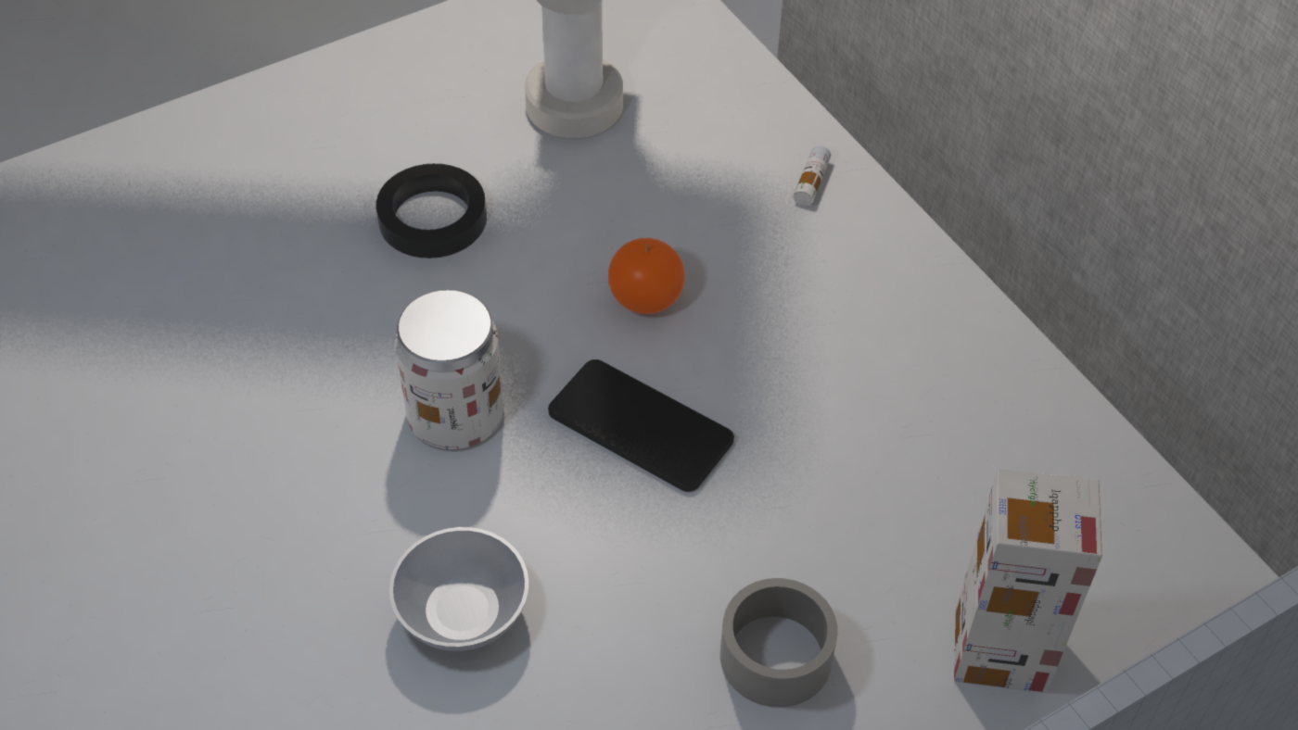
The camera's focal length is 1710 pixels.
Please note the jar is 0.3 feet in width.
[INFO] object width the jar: 0.3 feet.
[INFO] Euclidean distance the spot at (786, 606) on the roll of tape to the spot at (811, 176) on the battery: 1.7 feet.
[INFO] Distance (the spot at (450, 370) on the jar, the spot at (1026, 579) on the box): 1.8 feet.
